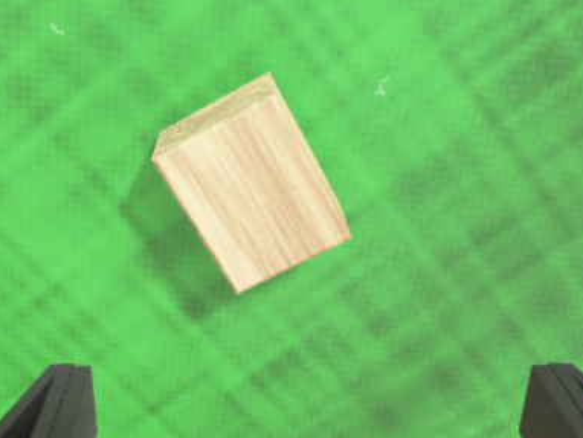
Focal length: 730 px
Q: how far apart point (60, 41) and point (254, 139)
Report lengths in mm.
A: roughly 42 mm
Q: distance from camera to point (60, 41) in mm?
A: roughly 132 mm
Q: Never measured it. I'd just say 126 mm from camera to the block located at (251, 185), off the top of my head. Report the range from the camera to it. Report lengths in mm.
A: roughly 127 mm
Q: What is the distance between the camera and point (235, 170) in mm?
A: roughly 125 mm
